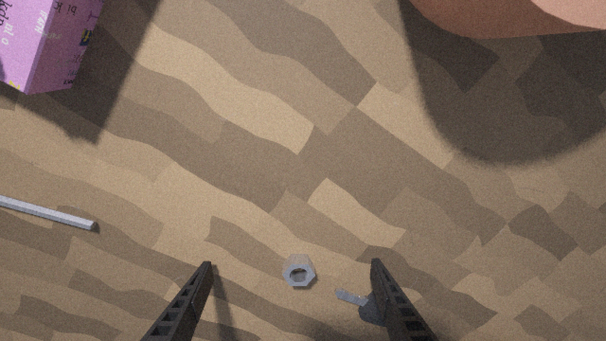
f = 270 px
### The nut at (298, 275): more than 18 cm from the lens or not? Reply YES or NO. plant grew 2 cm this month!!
NO.

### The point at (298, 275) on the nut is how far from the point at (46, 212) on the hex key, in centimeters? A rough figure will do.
Approximately 13 cm.

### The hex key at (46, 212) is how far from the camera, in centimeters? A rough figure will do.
Approximately 13 cm.

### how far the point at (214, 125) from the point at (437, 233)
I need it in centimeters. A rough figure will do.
Approximately 14 cm.

